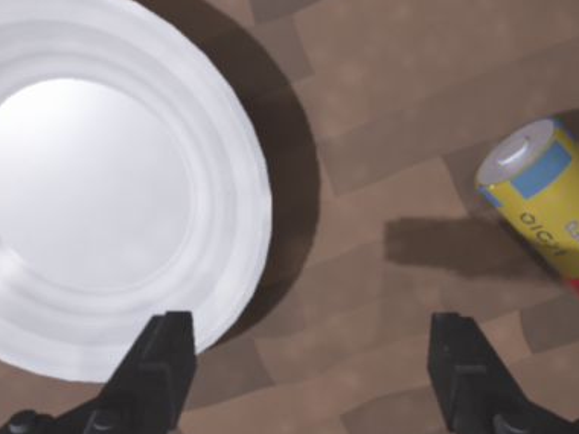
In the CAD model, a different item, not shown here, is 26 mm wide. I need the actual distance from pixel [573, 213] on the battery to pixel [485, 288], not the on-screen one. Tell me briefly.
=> Straight line: 56 mm.
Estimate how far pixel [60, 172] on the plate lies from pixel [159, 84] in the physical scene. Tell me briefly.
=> 55 mm
